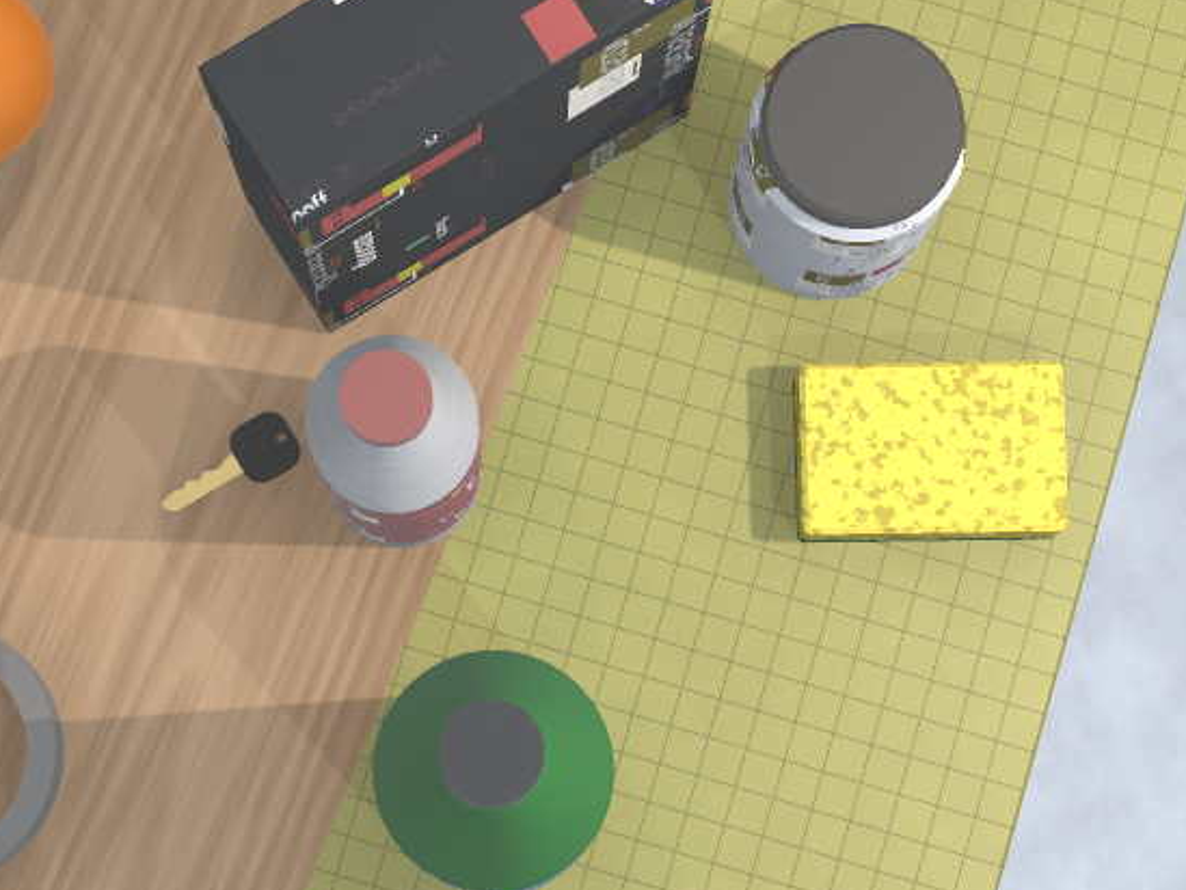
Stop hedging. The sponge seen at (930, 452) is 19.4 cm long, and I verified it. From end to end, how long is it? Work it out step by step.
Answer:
Real size = 19.4 cm (your figure)
There's nothing to calculate: the length is 19.4 cm.
